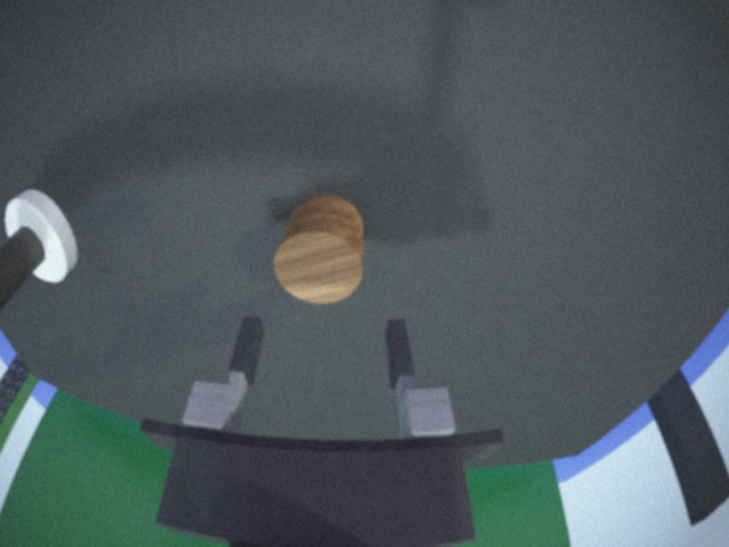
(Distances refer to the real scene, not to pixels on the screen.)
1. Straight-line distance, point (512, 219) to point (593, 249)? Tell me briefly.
Around 3.2 in, point to point.
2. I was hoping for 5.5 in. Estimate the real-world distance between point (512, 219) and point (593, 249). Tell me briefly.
Just about 3.2 in.
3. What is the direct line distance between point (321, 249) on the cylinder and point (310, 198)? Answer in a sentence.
I'd say 1.7 in.
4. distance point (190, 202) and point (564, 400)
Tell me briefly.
Just about 17.9 in.
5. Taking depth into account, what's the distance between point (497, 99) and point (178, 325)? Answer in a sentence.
My estimate is 11.8 in.
